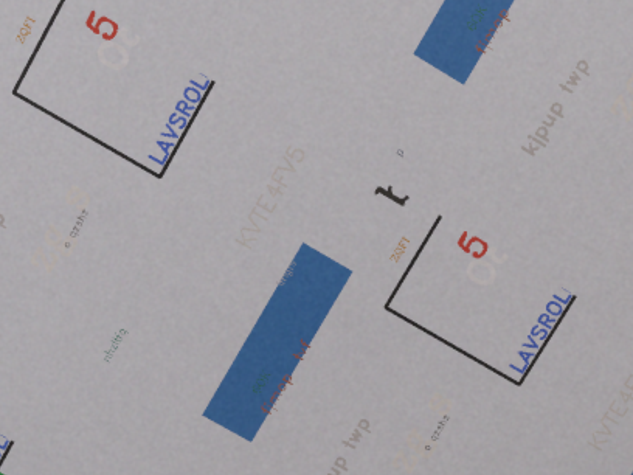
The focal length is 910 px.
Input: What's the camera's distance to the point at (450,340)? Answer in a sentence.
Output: Along the camera's viewing axis, the point at (450,340) is 222mm out.
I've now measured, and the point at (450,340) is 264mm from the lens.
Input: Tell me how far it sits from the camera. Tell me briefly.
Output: The scene depth at the point at (450,340) is 264mm.
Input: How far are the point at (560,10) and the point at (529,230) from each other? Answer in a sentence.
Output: The straight-line distance between the point at (560,10) and the point at (529,230) is 62mm.
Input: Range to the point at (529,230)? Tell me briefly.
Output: The scene depth at the point at (529,230) is 260mm.
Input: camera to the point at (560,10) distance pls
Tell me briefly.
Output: Measured from the camera, the point at (560,10) is 254mm away.
